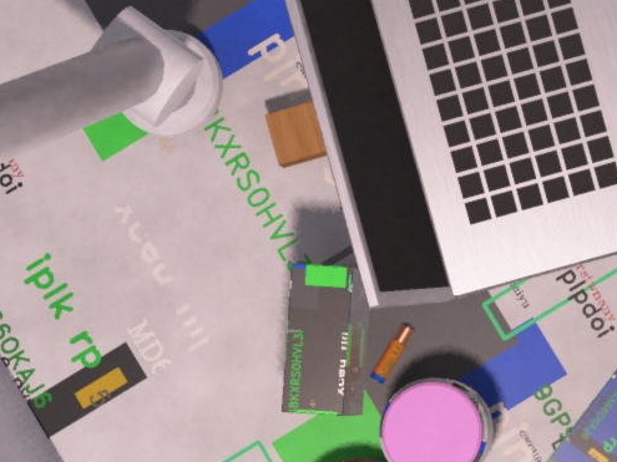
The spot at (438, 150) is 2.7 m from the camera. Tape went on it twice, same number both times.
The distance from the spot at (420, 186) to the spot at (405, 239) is 0.1 m.
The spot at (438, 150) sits 2.7 m from the camera.
